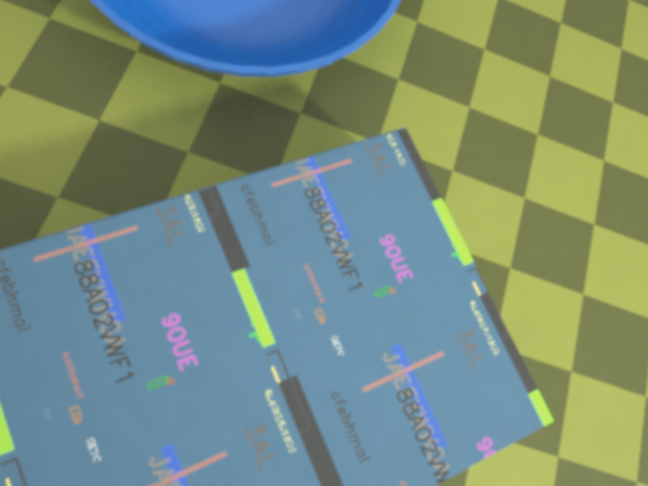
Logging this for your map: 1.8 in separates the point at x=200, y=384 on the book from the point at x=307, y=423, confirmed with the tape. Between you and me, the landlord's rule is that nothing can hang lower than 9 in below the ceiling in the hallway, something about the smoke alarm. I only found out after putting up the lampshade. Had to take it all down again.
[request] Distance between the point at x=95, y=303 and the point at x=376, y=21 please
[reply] 8 in
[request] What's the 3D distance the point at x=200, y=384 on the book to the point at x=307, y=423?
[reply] 1.8 in
